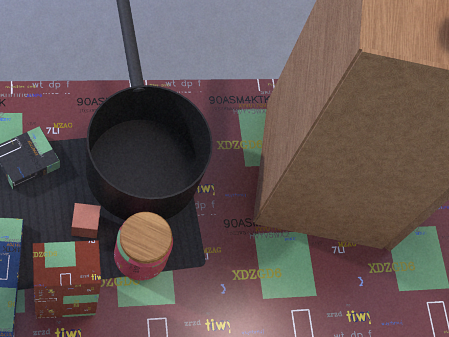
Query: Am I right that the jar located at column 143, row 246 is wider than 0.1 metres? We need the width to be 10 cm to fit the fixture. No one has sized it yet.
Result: no
